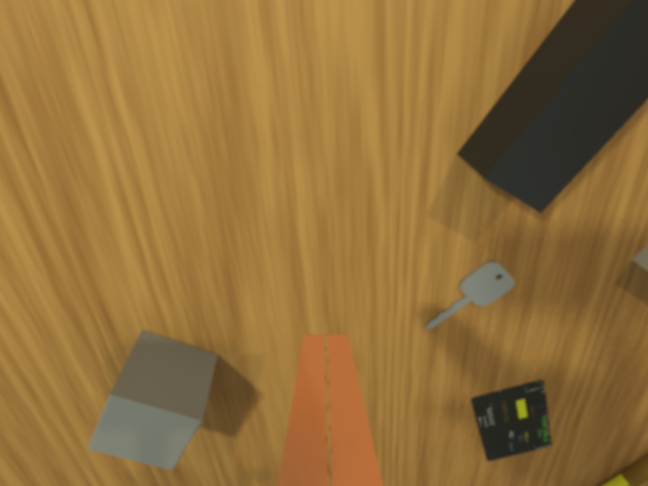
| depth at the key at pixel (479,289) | 24.6 cm |
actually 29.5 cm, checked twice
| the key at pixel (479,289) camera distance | 29.5 cm |
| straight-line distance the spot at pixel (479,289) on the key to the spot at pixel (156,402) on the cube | 23.8 cm |
